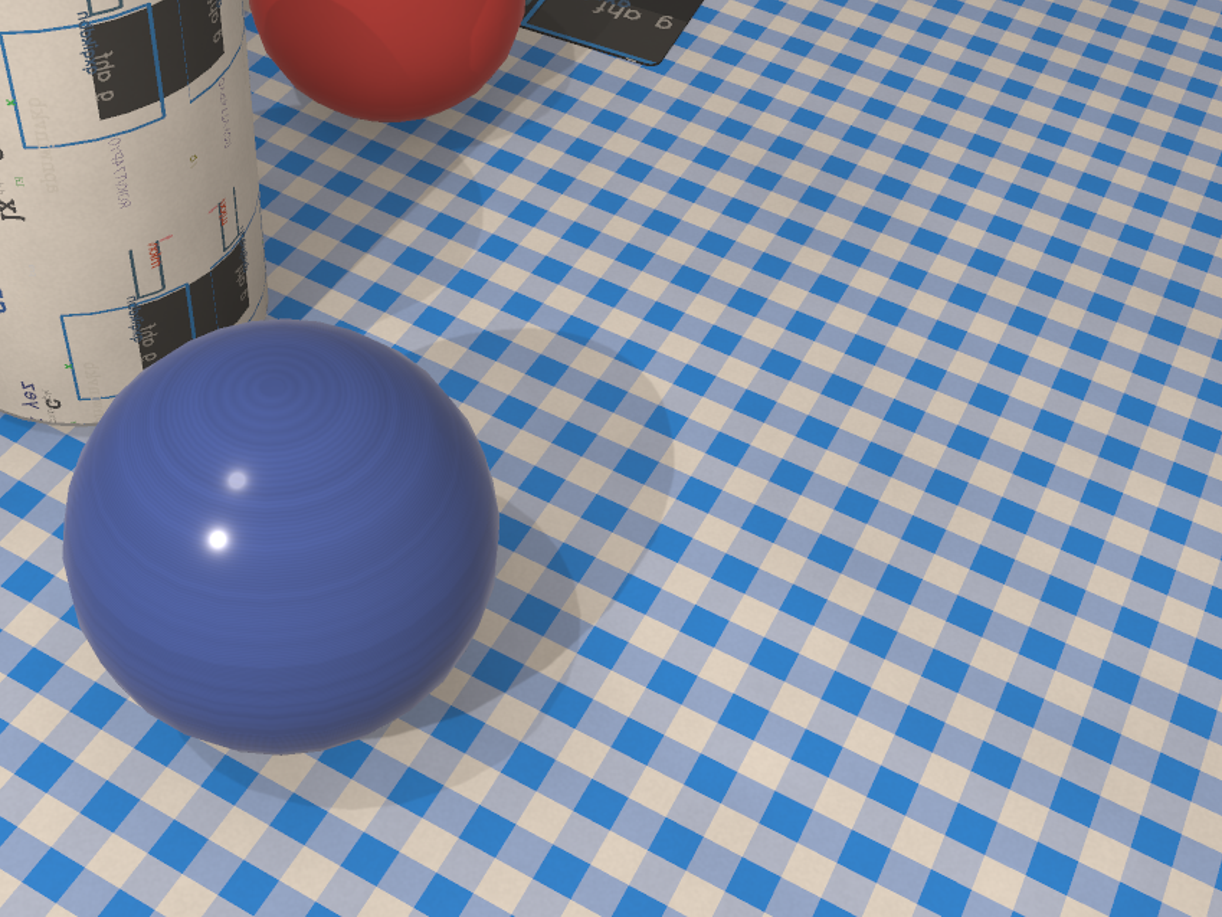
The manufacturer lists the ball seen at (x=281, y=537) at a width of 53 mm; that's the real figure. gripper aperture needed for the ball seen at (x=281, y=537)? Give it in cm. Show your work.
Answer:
Real size ≈ 5.3 cm (your figure)
So the width is 5.3 cm.
